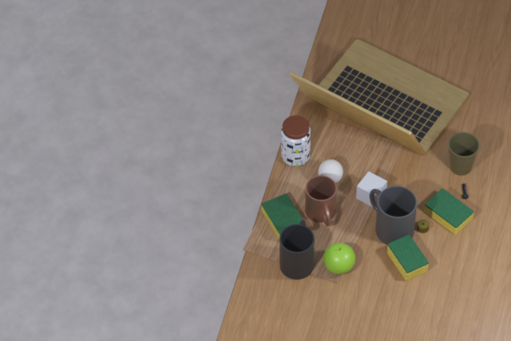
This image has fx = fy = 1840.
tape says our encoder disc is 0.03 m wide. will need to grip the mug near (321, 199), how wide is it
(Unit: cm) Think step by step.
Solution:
Distance ≈ 412.3 cm
Edge pixels: (305, 200), (335, 201)
Apparent size = √((335 - 305)² + (201 - 200)²) = 30 px
Real size = distance × apparent size / focal length = 412.3 × 30 / 1840 = 6.7 cm
